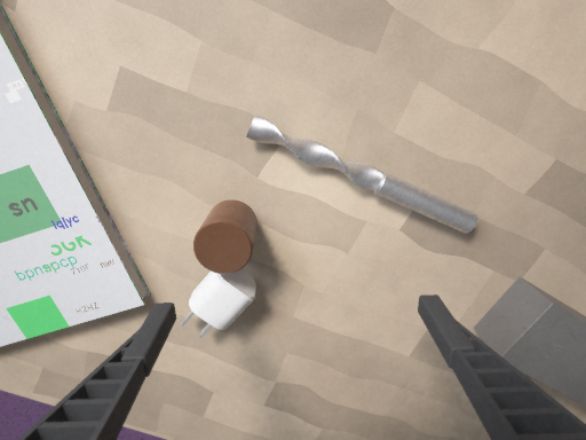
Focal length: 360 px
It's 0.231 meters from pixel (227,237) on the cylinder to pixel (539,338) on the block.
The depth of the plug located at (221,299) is 0.248 meters.
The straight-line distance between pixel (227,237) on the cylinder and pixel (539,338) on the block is 0.231 meters.
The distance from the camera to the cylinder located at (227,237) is 0.219 meters.
